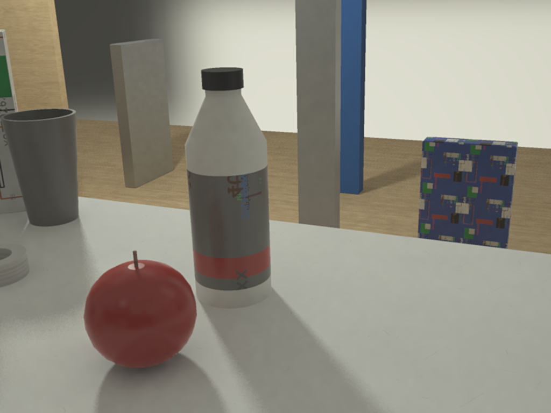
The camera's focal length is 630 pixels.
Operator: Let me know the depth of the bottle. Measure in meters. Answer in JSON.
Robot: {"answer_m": 0.443}
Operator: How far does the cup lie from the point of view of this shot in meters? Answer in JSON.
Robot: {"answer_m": 0.627}
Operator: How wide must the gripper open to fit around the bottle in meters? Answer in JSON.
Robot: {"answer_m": 0.058}
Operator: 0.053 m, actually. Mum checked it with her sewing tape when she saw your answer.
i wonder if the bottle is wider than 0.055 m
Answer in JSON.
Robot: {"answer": false}
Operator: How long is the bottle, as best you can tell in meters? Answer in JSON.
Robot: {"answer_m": 0.162}
